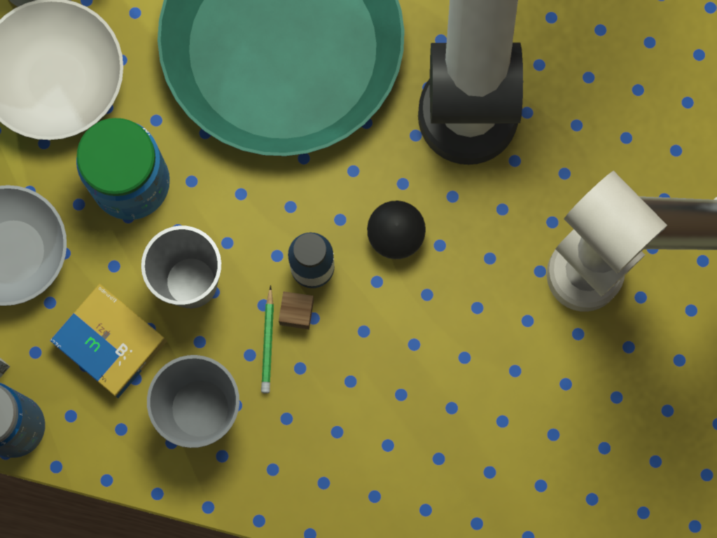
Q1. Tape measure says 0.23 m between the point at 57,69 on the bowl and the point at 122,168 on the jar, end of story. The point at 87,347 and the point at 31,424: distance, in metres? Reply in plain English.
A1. The 3D distance between the point at 87,347 and the point at 31,424 comes to 0.12 m.

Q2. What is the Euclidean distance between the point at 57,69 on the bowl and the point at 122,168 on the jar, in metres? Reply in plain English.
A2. Between the point at 57,69 on the bowl and the point at 122,168 on the jar, the distance is 0.23 m.

